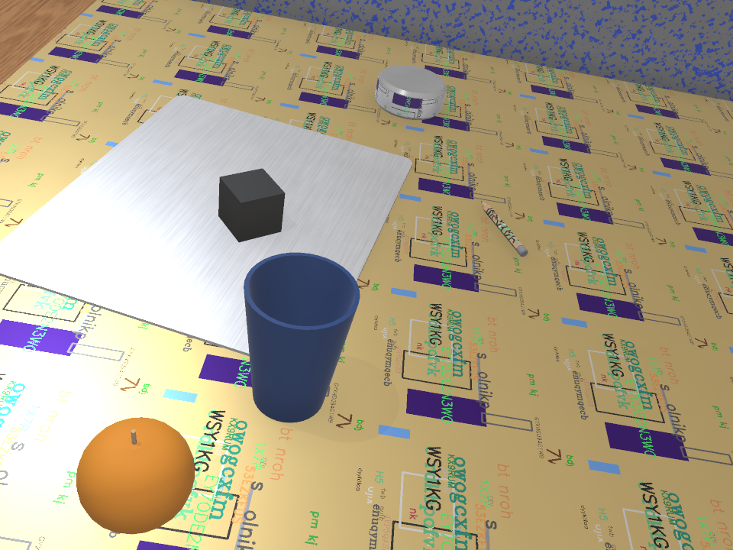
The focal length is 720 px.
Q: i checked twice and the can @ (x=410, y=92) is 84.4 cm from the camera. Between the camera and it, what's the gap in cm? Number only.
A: 84.4
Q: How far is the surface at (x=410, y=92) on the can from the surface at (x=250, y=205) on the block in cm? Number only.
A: 31.7
